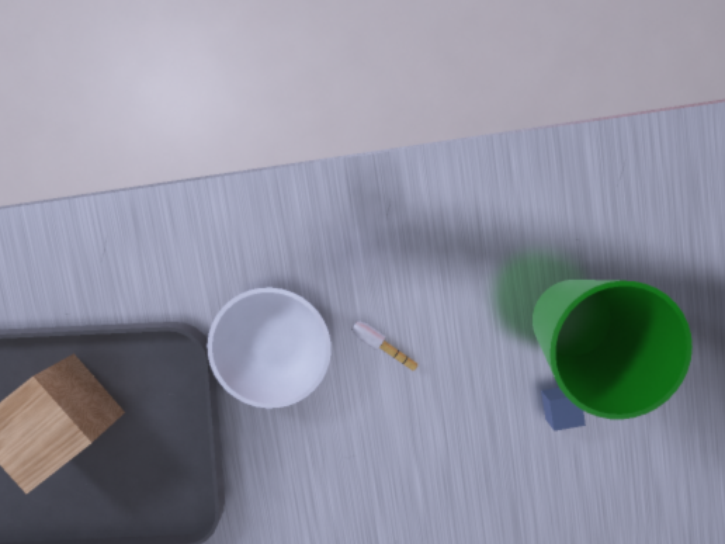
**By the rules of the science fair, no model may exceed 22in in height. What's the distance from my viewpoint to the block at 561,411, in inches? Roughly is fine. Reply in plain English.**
The distance from the camera to the block at 561,411 is 17in.

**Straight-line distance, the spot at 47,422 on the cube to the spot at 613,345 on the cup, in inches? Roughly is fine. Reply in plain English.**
Going straight from the spot at 47,422 on the cube to the spot at 613,345 on the cup covers 14in.

